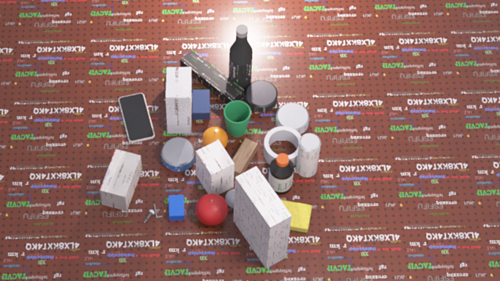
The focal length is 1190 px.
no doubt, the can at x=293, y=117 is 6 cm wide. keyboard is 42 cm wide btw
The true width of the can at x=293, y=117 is 6 cm.
